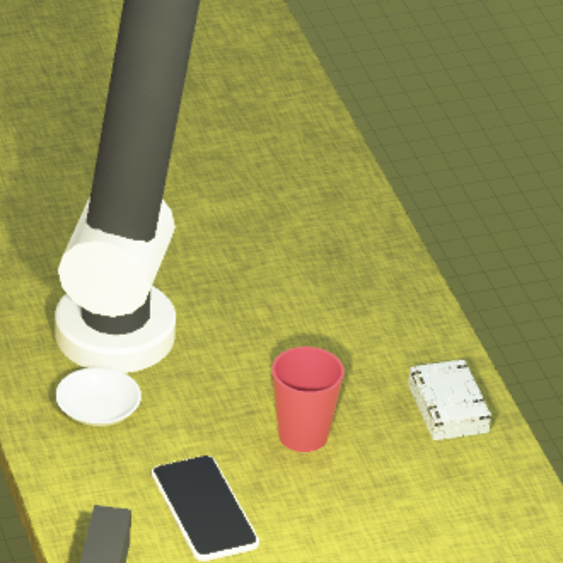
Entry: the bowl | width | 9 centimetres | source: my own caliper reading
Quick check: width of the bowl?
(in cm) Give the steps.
Actual size = 9.0 cm (as stated)
No estimate is needed, so the answer is 9.0 cm.
